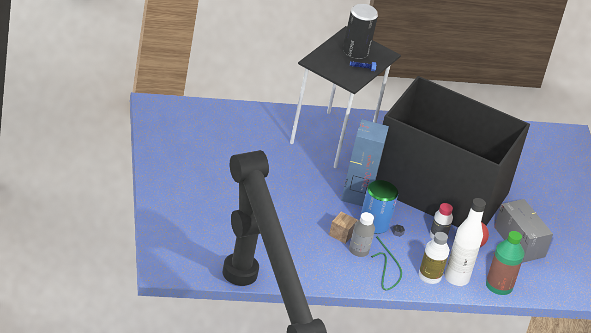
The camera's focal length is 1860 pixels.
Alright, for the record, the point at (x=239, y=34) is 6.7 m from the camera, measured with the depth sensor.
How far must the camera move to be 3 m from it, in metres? 3.7
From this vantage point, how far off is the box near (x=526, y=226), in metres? 4.56
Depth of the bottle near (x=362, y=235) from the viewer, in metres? 4.45
